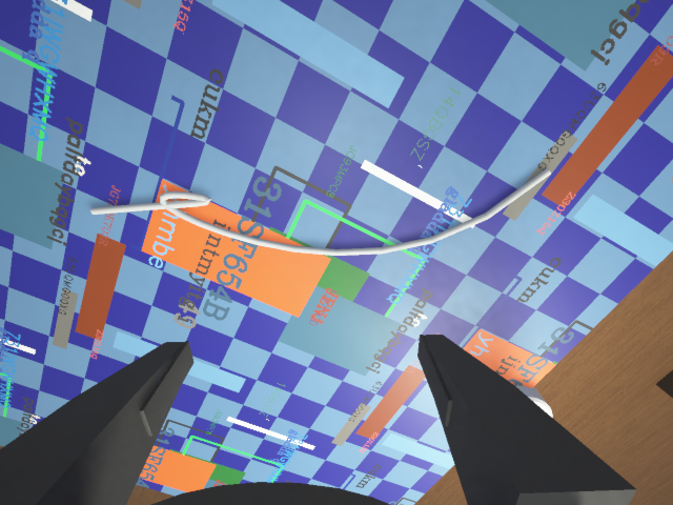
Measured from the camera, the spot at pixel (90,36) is 24 cm away.
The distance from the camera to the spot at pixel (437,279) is 33 cm.
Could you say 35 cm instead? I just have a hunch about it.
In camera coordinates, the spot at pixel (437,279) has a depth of 33 cm.
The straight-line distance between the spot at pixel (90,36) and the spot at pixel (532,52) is 36 cm.
